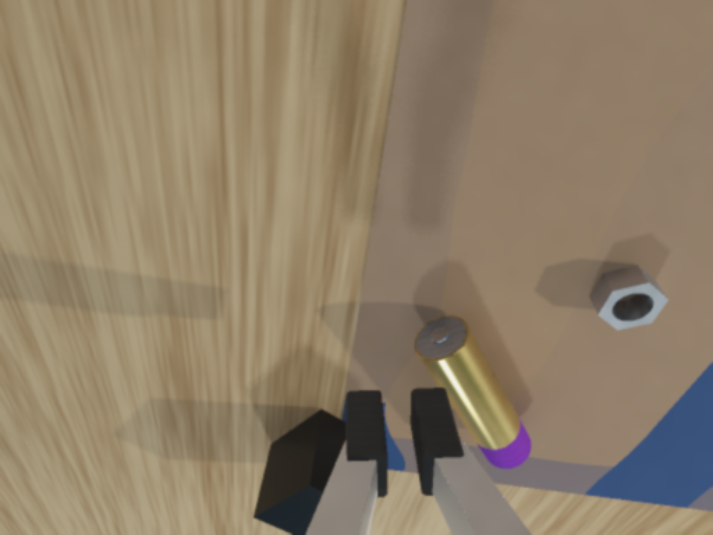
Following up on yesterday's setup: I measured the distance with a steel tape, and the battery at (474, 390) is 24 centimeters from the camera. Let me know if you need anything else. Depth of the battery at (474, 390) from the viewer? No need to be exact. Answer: 24 centimeters
